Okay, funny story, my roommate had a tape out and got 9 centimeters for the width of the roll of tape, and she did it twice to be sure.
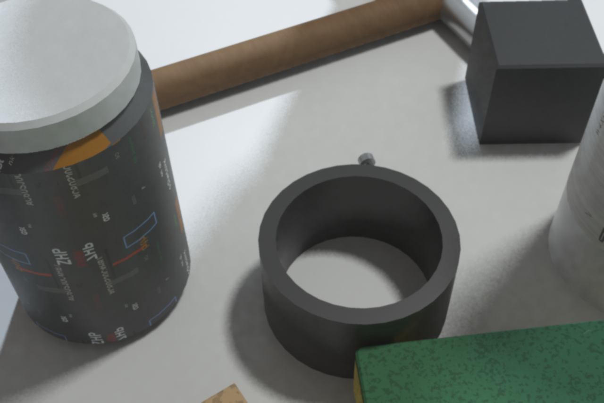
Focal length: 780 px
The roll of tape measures 9 centimeters across.
